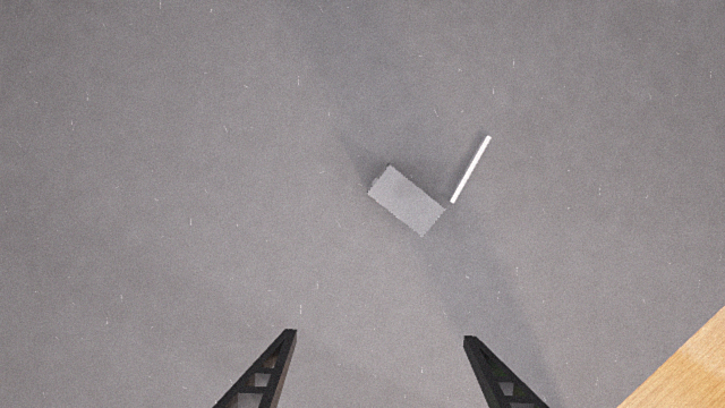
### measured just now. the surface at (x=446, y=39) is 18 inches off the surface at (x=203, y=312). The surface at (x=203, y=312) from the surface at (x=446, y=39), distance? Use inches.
18 inches

